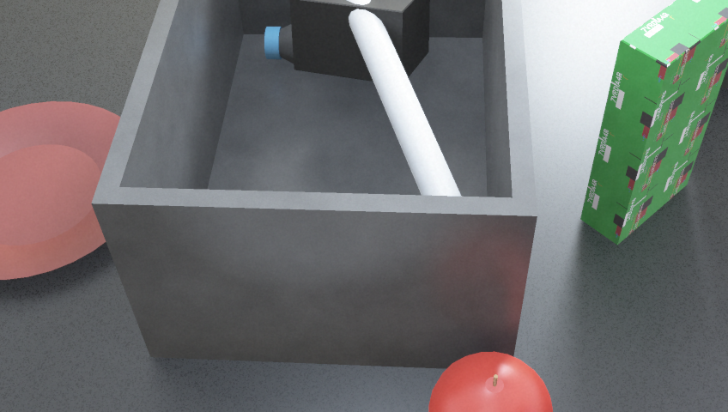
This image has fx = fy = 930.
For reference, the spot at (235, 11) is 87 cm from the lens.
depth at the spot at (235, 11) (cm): 87
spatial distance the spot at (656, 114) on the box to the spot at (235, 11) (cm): 41.8
